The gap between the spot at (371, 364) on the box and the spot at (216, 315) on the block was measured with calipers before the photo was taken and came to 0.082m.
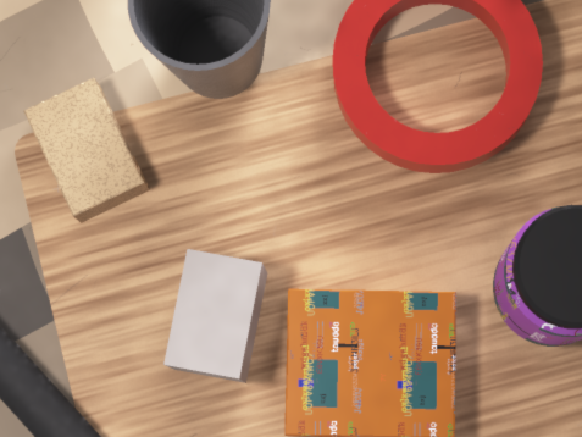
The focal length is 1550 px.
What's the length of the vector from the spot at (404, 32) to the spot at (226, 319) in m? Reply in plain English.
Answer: Straight line: 0.188m.
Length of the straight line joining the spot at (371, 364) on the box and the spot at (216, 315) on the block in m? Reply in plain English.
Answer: Straight line: 0.082m.
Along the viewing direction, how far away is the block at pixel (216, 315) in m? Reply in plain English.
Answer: That's 0.769m.
